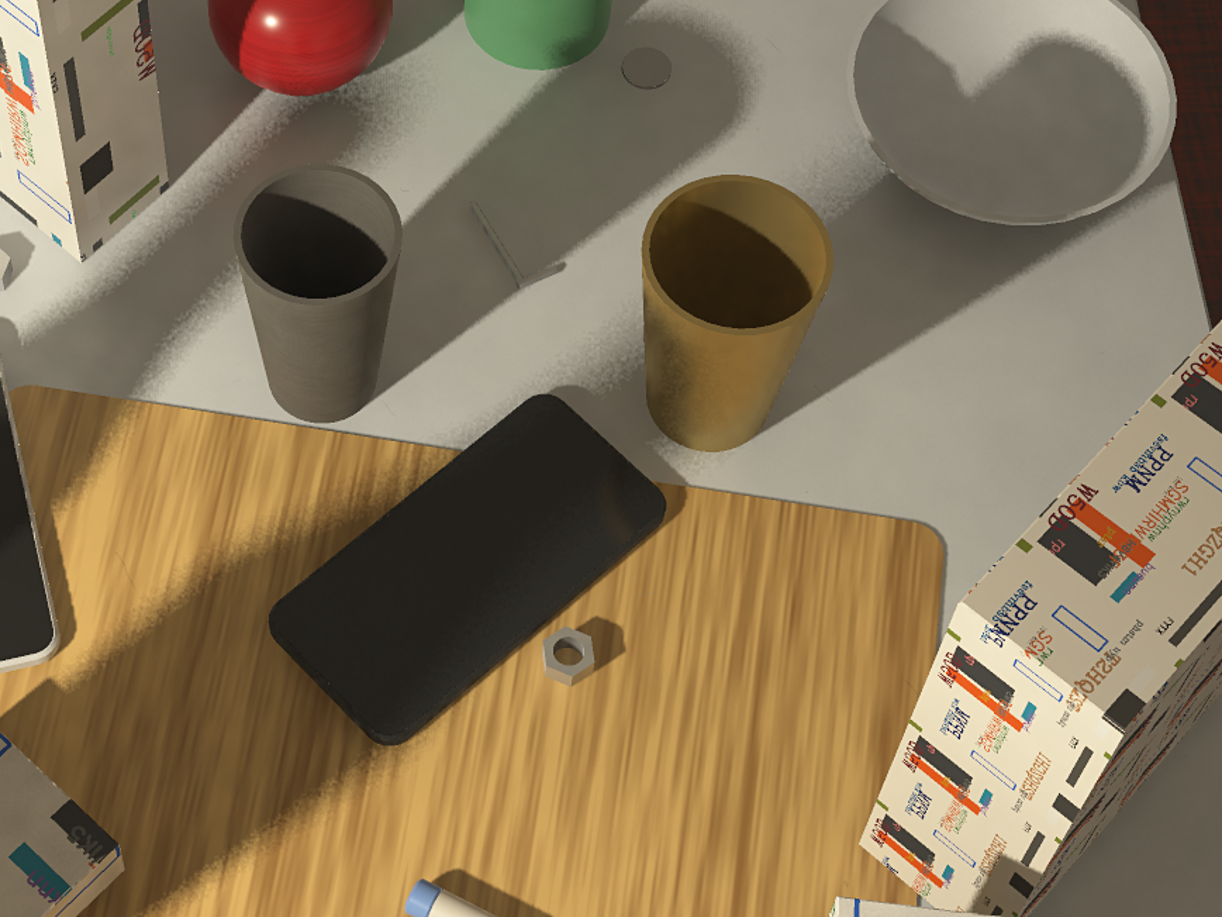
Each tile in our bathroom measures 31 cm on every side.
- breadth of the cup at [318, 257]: 6 cm.
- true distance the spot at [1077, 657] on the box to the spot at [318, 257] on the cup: 39 cm.
